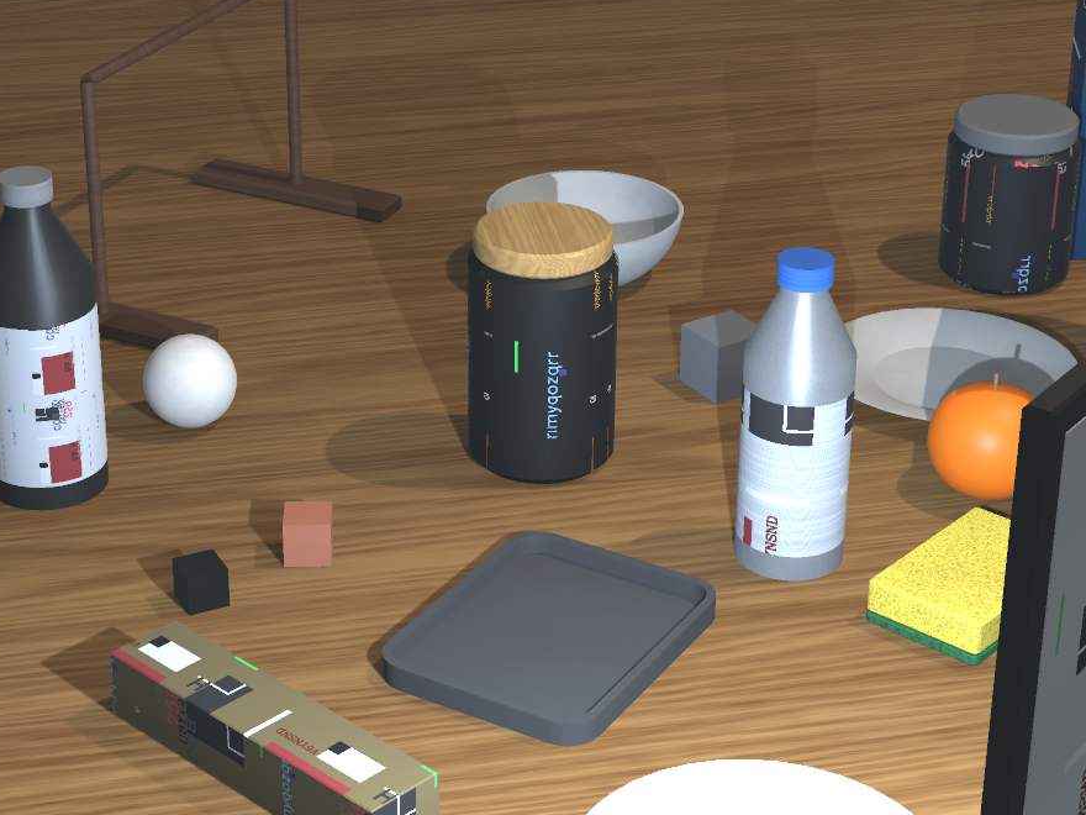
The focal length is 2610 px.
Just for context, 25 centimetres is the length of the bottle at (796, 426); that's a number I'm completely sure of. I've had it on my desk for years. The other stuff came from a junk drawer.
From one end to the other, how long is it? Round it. 25 centimetres
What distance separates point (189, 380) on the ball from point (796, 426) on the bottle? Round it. 51 centimetres
